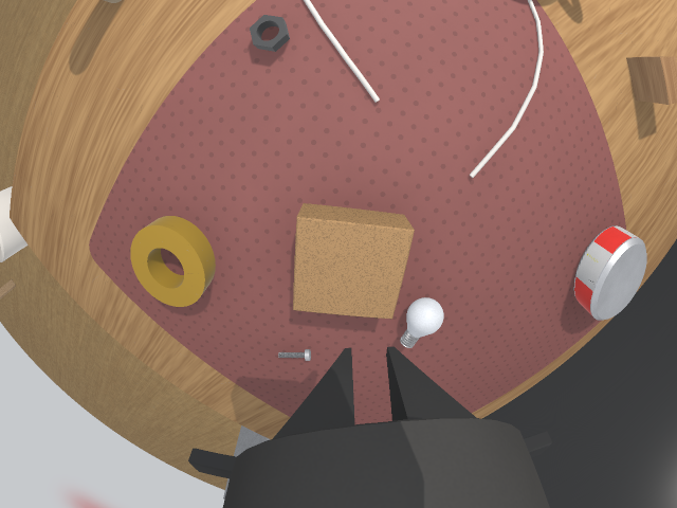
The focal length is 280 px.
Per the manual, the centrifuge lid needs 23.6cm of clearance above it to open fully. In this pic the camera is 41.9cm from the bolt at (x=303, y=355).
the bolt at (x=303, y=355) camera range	41.9cm
